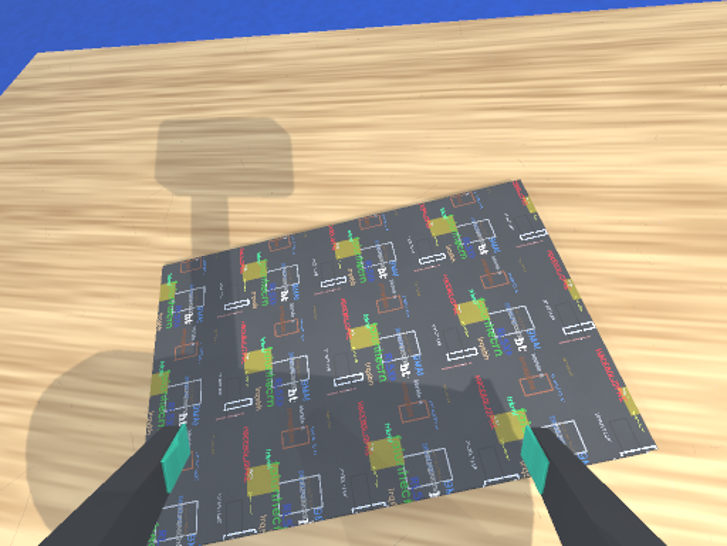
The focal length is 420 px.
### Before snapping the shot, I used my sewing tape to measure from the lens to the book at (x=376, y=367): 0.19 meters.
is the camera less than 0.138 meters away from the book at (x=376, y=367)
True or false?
false

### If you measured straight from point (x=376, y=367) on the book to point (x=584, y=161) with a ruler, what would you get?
0.168 meters

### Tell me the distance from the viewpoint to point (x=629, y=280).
0.201 meters

